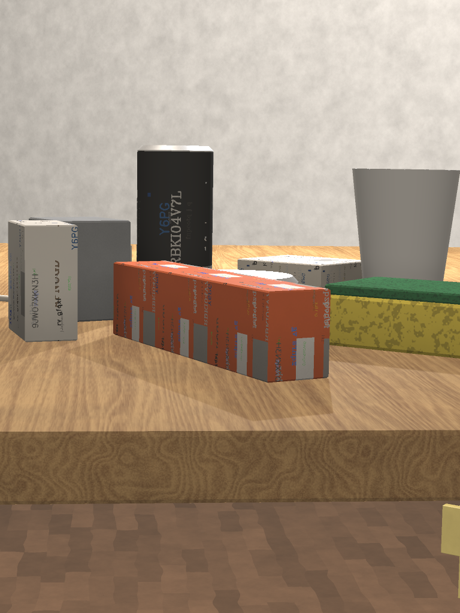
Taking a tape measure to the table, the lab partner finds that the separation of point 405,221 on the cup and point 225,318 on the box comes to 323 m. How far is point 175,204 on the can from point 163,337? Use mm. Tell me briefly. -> Around 356 millimetres, point to point.
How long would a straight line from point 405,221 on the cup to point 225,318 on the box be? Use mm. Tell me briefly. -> 323 m can't be right. It looks like about 323 millimetres.
